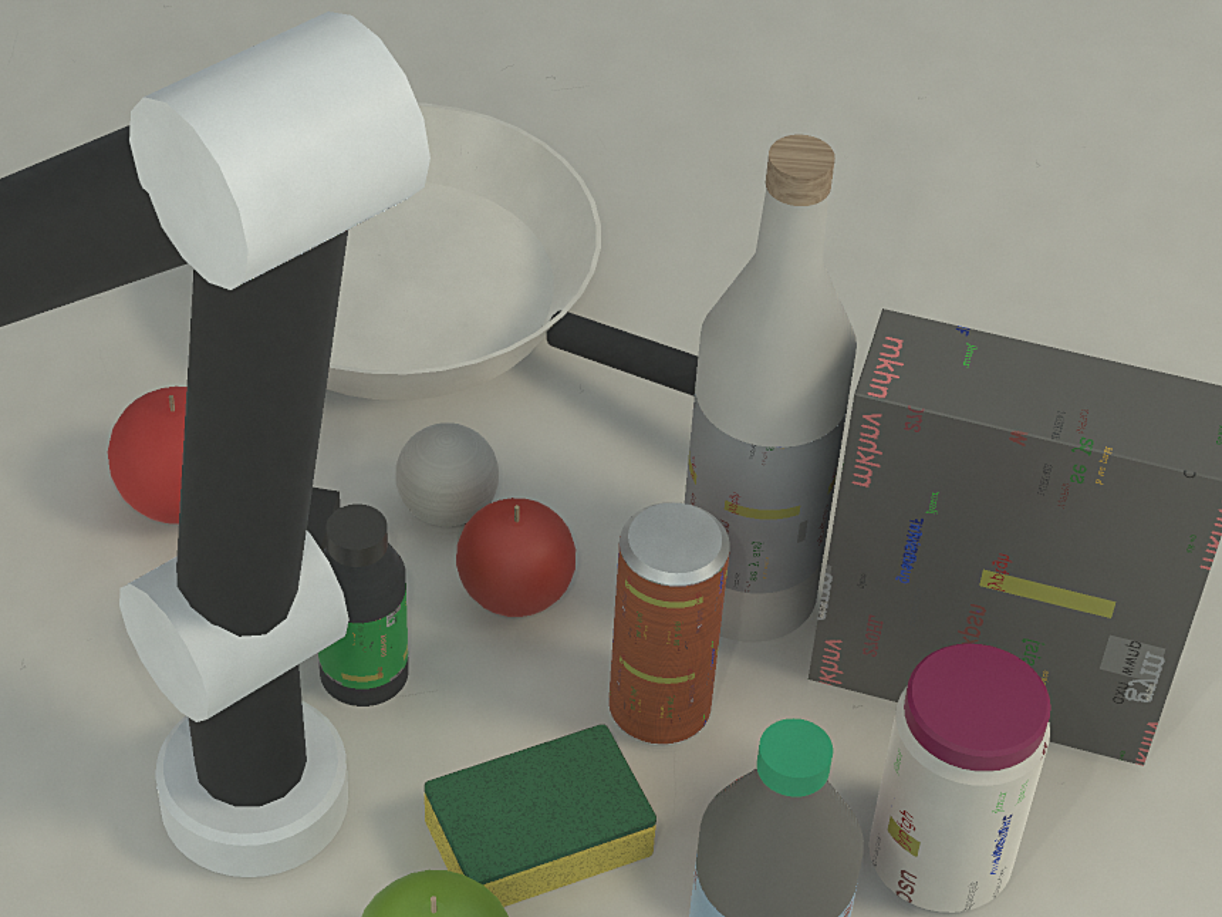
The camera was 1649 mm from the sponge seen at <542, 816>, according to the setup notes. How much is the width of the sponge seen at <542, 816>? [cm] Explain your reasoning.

Distance = 164.9 cm (your figure)
Endpoints: (518, 750), (563, 887)
Size in the image = sqrt((563 - 518)^2 + (887 - 750)^2) = 144 px
Focal length ≈ 2480 px
Real size = distance * size in the image / focal length = 164.9 * 144 / 2480 = 9.6 cm
